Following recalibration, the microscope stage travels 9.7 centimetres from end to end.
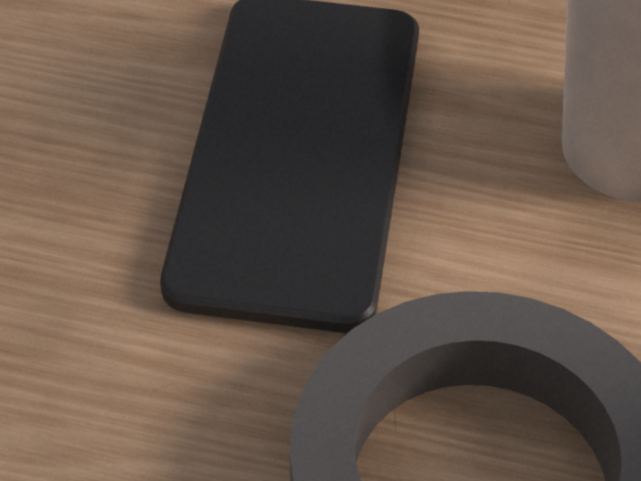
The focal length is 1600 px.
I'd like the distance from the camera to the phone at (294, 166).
54.5 centimetres.
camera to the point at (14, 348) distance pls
50.6 centimetres.
